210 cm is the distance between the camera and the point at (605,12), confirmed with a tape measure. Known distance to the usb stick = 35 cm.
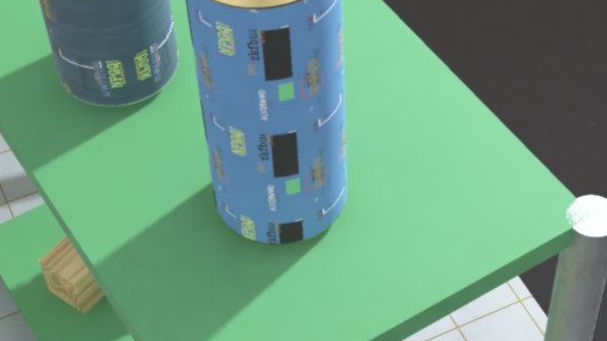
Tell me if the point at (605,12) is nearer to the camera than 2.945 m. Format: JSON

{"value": true}

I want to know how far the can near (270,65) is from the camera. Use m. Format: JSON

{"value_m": 0.431}

